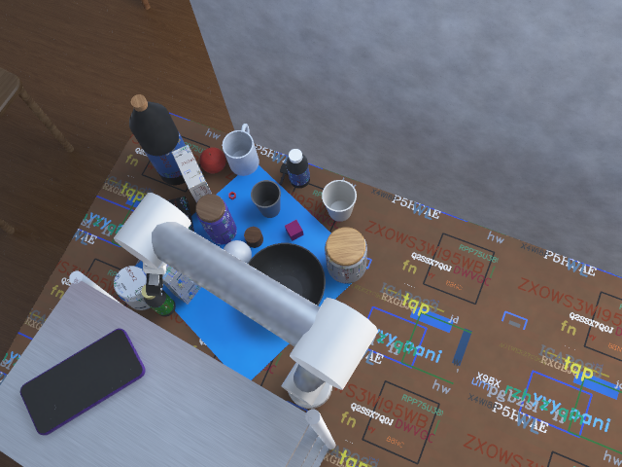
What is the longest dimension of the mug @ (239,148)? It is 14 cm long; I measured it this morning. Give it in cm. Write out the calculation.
Physical span = 14.0 cm (as stated)
So the length is 14.0 cm.
